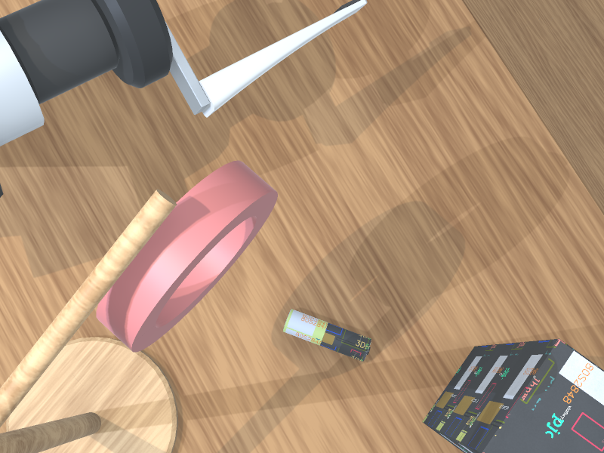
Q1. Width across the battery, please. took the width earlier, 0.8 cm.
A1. 0.8 cm

